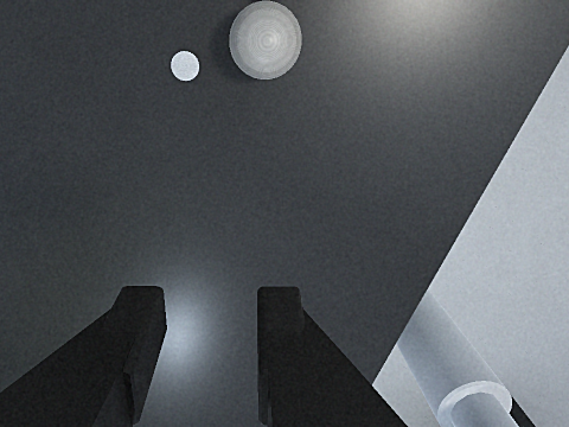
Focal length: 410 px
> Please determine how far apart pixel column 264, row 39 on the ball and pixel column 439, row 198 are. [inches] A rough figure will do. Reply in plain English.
About 9in, straight-line.
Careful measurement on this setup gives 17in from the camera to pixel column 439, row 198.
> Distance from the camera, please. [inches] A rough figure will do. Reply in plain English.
It's 17in away.
